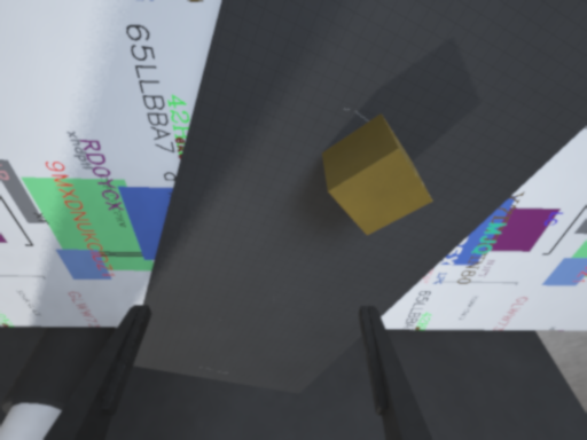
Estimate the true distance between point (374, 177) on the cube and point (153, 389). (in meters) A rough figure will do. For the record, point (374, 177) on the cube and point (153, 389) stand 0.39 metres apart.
0.39
